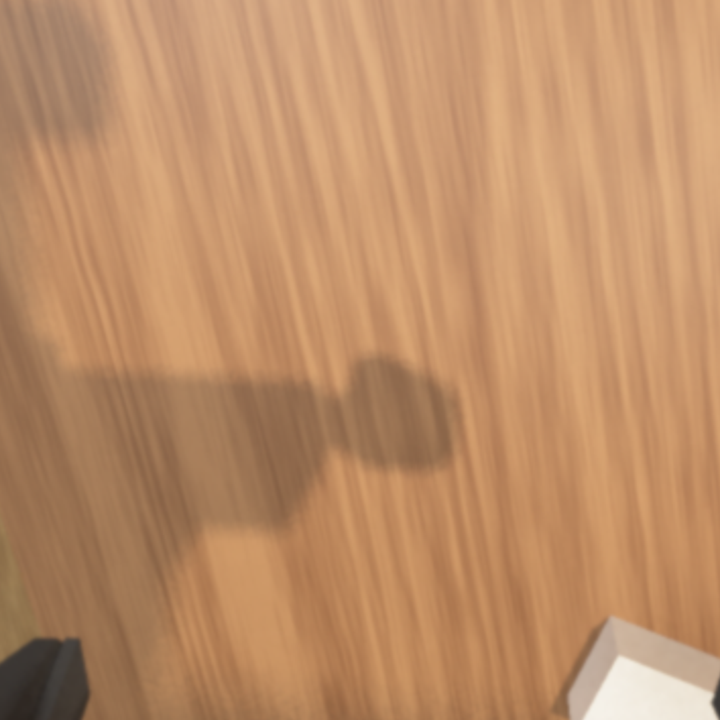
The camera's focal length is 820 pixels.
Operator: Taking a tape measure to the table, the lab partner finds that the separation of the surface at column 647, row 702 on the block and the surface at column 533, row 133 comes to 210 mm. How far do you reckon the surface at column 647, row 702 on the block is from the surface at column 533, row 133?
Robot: 210 mm
